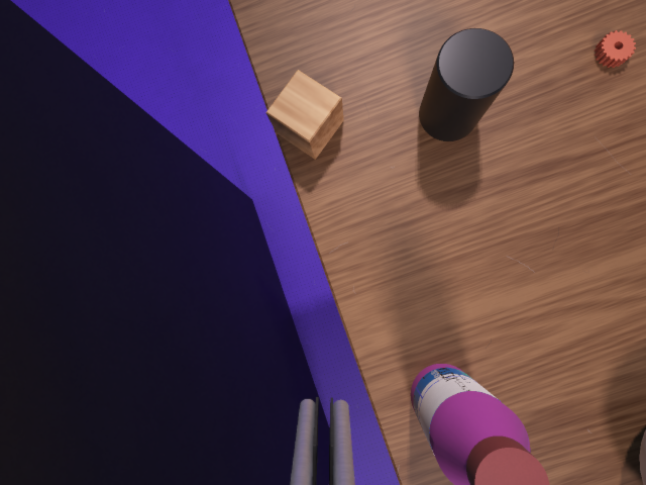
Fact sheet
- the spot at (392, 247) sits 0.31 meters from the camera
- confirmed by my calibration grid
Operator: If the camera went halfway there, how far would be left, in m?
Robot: 0.155 meters
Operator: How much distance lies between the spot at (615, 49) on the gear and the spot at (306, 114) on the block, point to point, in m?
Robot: 0.247 meters
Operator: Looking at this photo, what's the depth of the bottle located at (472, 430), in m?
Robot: 0.187 meters
